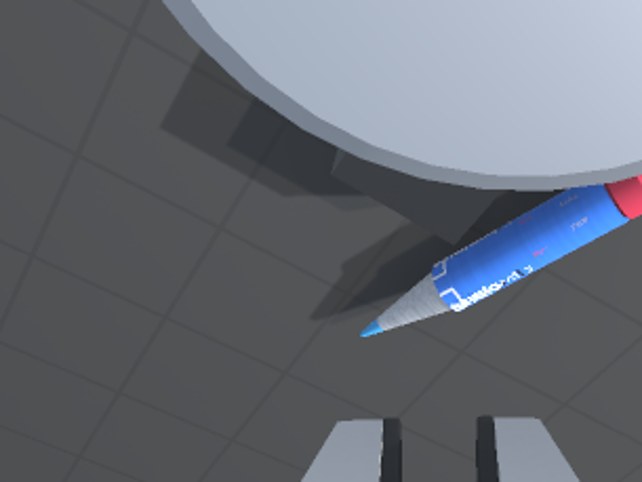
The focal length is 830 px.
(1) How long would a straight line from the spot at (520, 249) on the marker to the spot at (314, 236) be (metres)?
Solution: roughly 0.057 meters
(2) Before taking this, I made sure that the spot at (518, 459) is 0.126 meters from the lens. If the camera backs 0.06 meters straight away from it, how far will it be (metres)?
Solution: 0.186 meters
